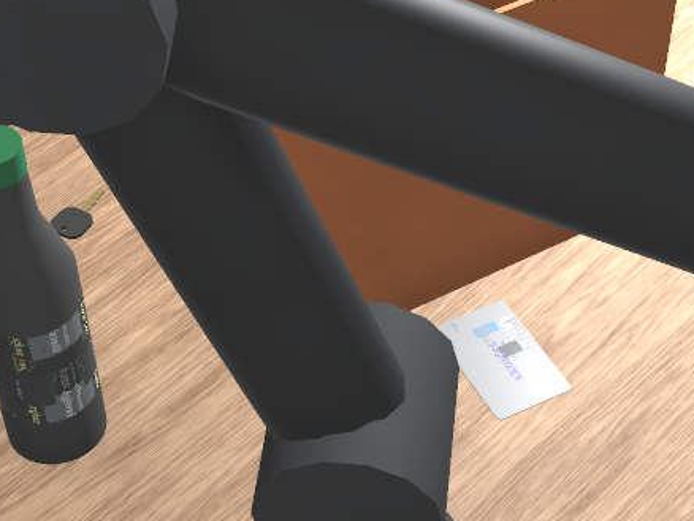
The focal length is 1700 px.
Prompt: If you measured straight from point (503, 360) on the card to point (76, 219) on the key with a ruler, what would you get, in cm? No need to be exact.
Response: 31 centimeters

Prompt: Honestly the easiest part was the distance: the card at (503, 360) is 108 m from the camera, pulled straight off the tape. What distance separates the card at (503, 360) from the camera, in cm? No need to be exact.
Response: About 108 centimeters, going by the photo. Is 108 m a typo?

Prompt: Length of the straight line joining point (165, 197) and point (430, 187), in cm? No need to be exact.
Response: 37 centimeters

